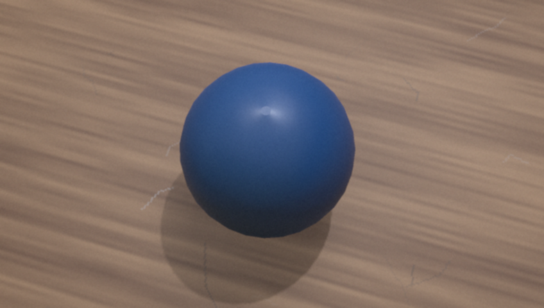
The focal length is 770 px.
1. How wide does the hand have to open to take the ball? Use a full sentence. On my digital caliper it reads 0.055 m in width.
Measured across, the ball comes to 0.055 m.
